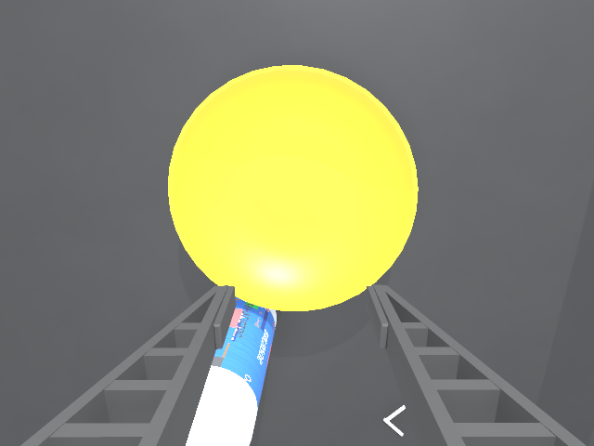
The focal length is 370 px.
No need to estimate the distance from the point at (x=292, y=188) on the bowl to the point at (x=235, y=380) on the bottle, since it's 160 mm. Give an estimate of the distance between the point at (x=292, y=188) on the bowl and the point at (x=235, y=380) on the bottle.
160 mm
